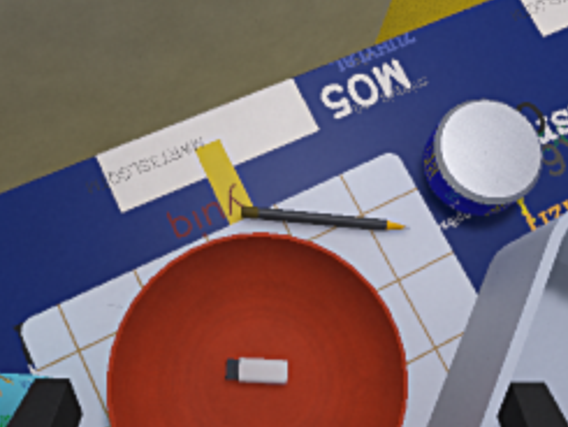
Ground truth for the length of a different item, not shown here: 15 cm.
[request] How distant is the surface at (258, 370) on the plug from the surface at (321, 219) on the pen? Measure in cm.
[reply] around 12.1 cm
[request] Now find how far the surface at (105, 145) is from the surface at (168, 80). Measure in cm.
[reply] around 19.2 cm
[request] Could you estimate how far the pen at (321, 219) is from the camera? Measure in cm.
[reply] around 41.8 cm
